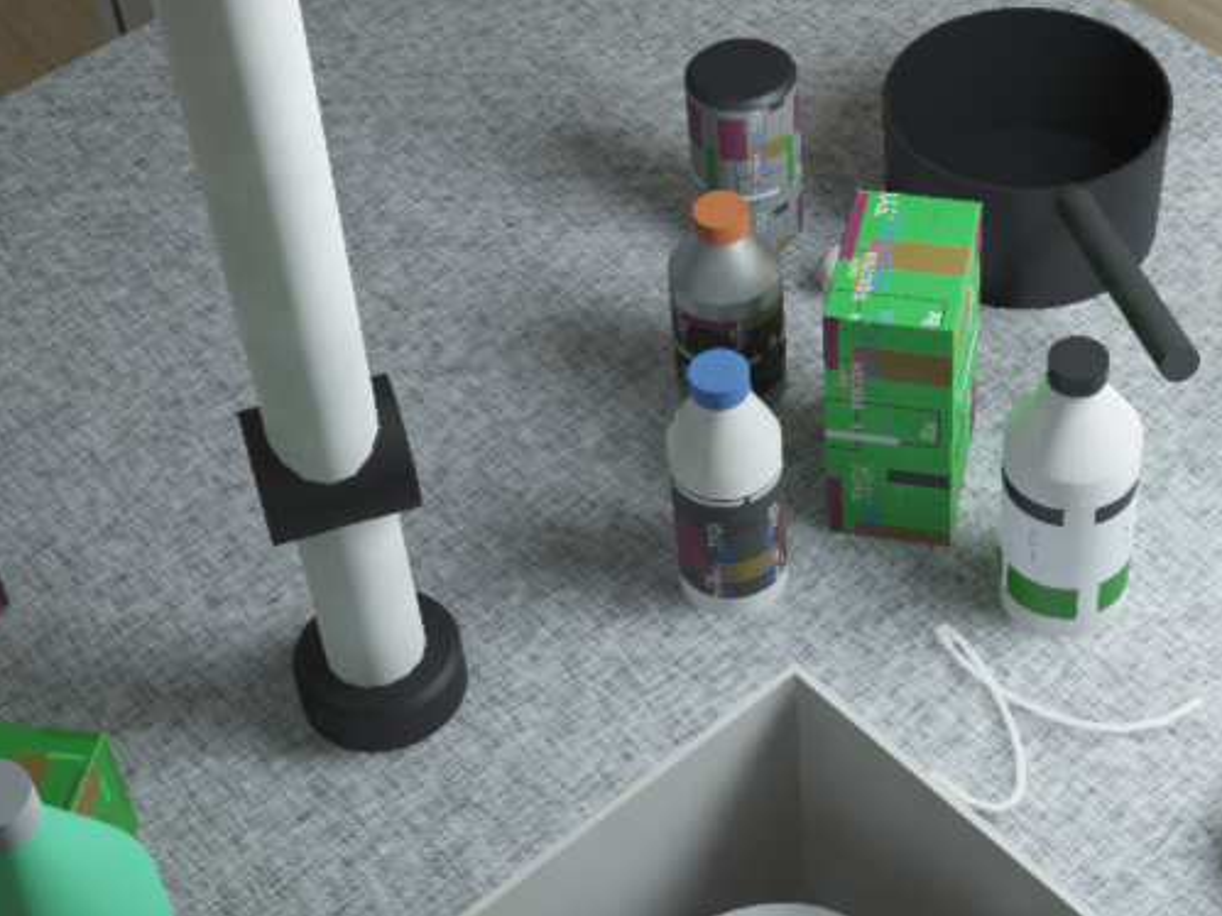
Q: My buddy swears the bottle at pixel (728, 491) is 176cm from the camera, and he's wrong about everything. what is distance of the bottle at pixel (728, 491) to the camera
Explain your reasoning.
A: Physical size ≈ 5.6 cm
Opposite edges: (672, 487), (782, 479)
Size in the image = √((782 − 672)² + (487 − 479)²) = 110 px
Focal length ≈ 2510 px
Distance = focal length × physical size / size in the image = 2510 × 5.6 / 110 = 127.8 cm
